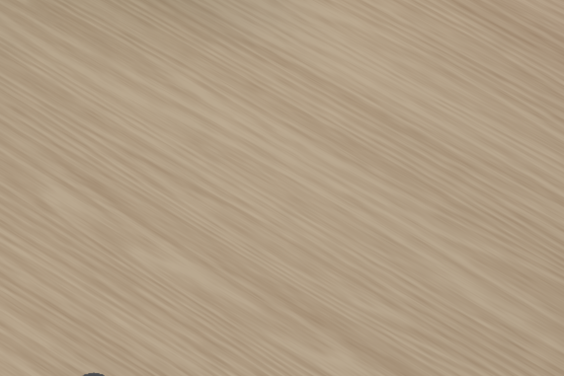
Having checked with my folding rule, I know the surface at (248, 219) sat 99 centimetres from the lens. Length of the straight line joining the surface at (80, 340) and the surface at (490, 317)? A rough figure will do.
I get 17 centimetres.
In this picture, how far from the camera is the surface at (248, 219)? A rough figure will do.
It's 99 centimetres, as stated.
